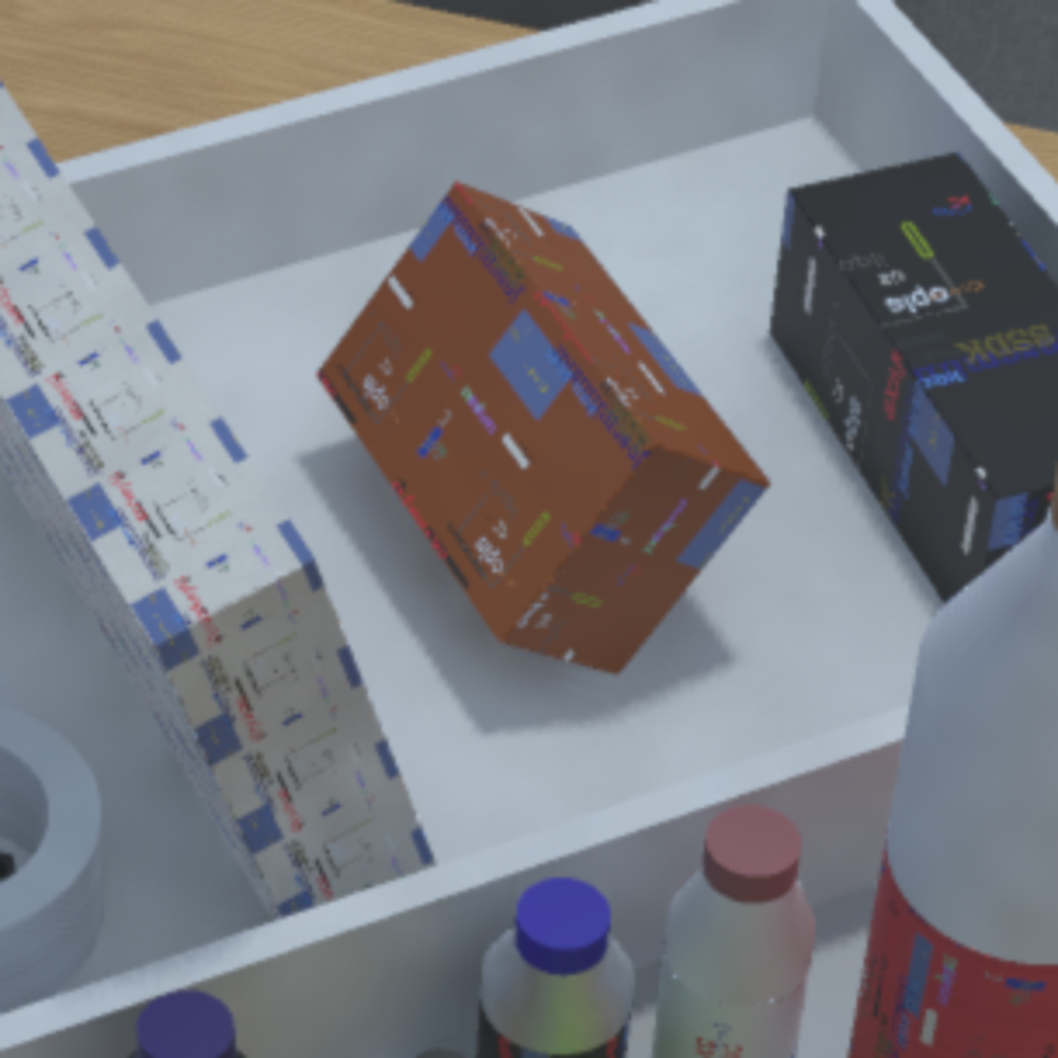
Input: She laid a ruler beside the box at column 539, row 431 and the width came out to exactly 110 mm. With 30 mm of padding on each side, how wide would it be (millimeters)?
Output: That comes to 170 mm.
